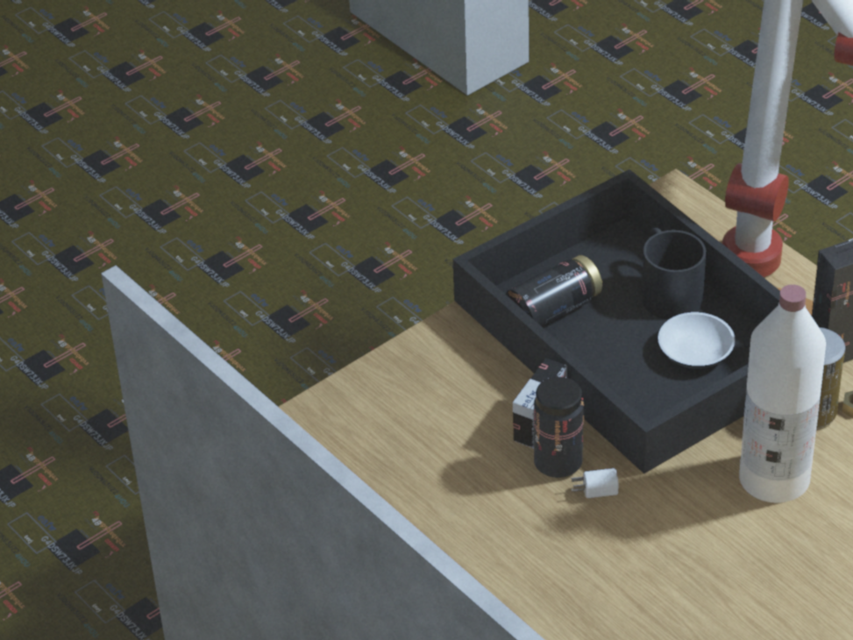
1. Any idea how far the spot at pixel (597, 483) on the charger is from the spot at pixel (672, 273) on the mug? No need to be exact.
0.3 meters
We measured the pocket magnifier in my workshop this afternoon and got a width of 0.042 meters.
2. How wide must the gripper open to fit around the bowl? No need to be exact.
0.1 meters
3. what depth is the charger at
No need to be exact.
3 meters
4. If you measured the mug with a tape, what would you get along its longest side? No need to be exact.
0.1 meters
